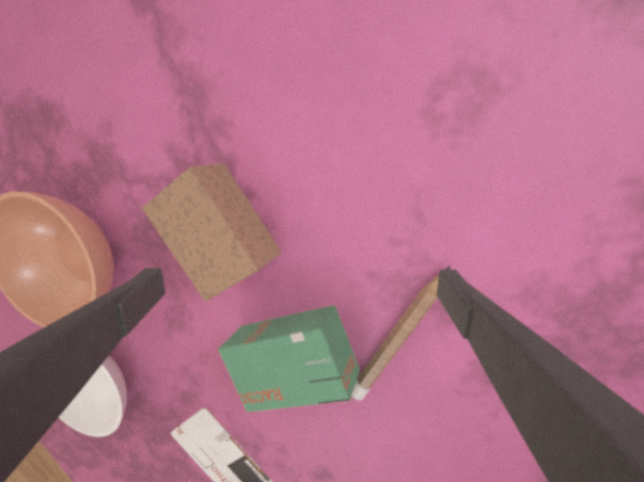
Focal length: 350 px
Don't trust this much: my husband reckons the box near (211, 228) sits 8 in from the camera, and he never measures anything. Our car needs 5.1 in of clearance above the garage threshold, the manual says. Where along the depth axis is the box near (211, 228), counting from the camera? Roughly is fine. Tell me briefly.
The camera is 7 in from the box near (211, 228).
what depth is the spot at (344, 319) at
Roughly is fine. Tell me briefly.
The spot at (344, 319) sits about 9 in away.
